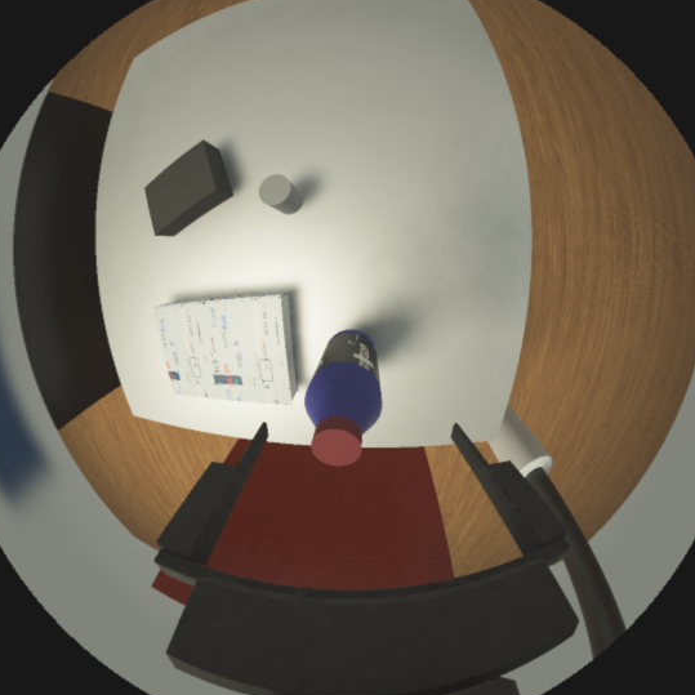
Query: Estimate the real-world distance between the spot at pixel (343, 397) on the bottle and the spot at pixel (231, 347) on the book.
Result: 0.164 m.
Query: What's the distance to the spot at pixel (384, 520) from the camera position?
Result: 0.529 m.
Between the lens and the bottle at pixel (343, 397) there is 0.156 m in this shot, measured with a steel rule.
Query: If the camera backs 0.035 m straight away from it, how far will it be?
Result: 0.191 m.
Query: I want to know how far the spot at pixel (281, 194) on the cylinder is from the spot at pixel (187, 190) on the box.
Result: 0.121 m.
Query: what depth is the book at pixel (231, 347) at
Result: 0.255 m.
